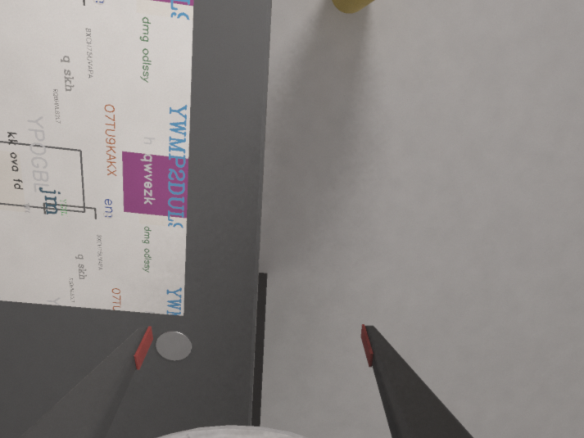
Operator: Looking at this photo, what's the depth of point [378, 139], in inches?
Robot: The range from the camera to point [378, 139] is 40.7 inches.
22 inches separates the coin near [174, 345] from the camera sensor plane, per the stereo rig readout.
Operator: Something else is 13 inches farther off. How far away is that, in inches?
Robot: That comes to 35 inches.
